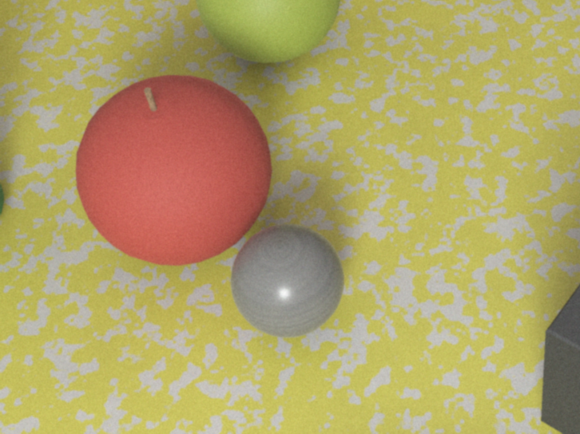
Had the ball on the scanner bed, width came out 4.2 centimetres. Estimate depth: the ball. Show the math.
True span: about 4.2 cm, as given
Edge pixels: (247, 240), (327, 320)
Apparent span = sqrt((327 - 247)^2 + (320 - 240)^2) = 113 px
Focal length: about 1100 px
Distance from the camera = focal length * true span / apparent span = 1100 * 4.2 / 113 = 40.9 cm
